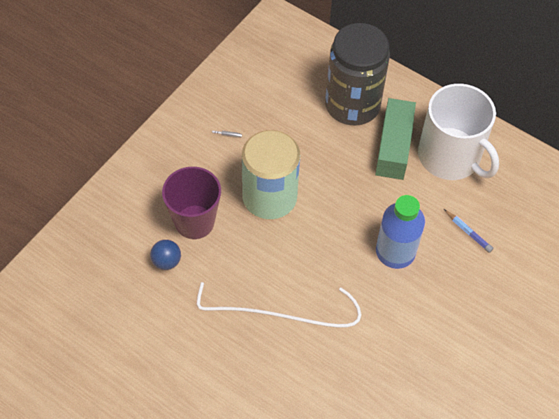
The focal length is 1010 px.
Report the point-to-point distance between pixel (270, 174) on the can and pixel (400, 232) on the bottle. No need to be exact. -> roughly 0.2m
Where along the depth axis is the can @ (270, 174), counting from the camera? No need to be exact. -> roughly 1.3m
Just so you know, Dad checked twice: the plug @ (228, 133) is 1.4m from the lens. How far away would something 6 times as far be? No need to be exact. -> 8.4m
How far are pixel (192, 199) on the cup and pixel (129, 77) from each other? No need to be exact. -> roughly 1.2m
